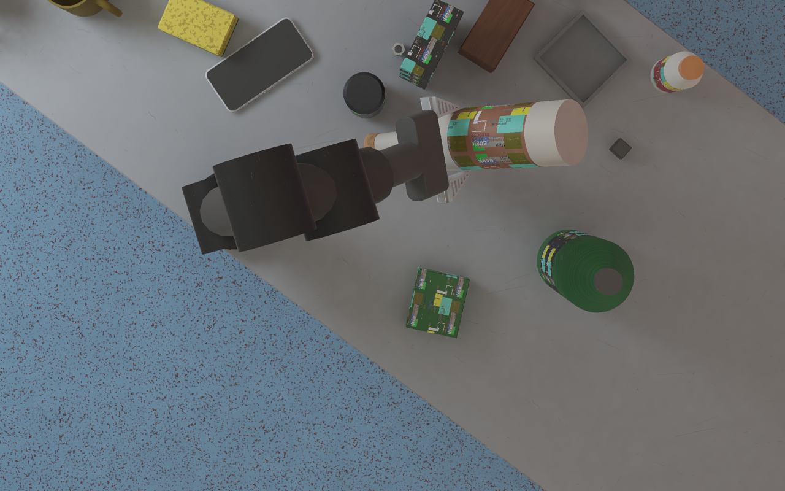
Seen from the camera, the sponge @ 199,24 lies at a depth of 163 centimeters.
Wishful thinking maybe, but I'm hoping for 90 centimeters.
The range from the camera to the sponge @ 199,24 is 163 centimeters.
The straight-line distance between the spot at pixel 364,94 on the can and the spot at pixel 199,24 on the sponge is 26 centimeters.
